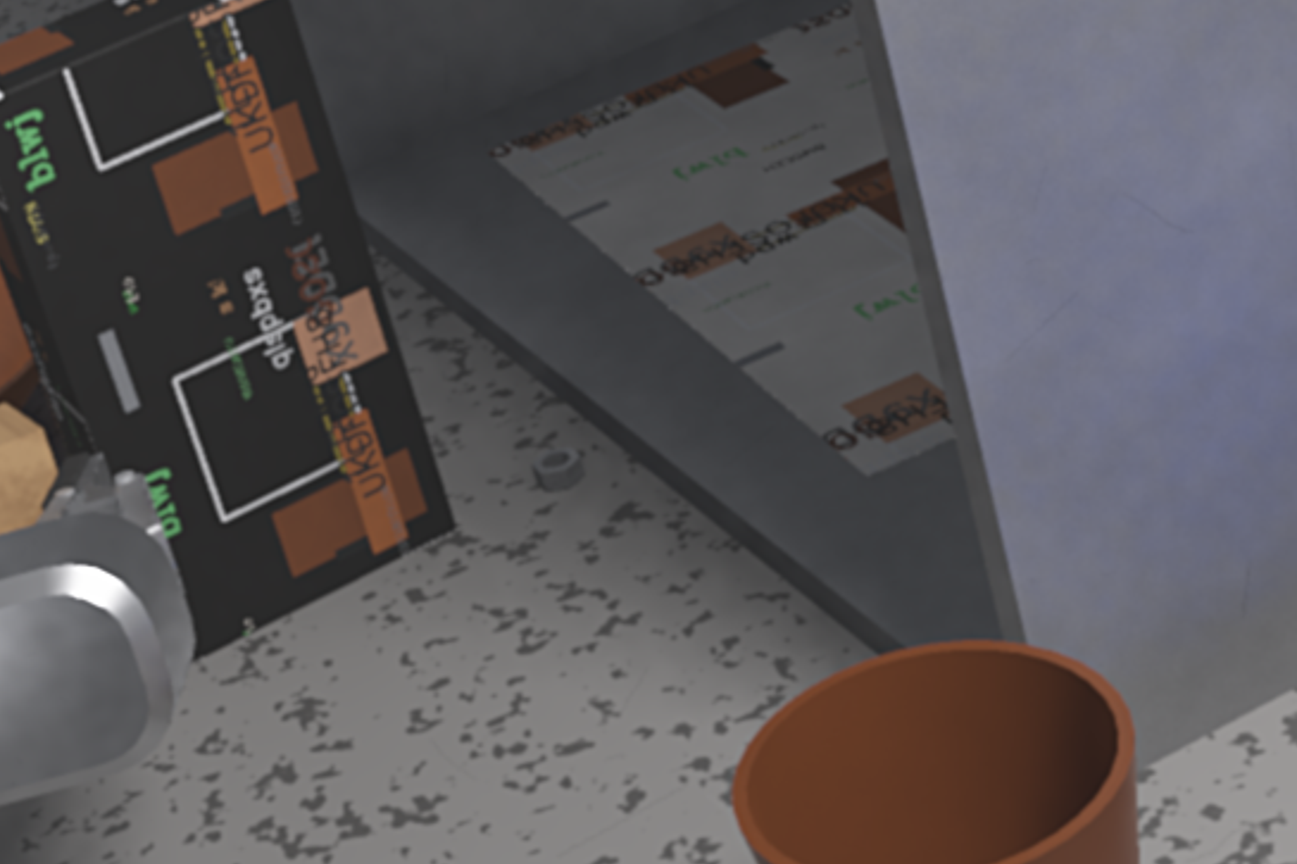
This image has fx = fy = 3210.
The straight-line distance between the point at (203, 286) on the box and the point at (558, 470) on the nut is 12.6cm.
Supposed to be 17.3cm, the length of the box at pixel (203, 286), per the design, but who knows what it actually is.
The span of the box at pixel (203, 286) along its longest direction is 18.1cm.
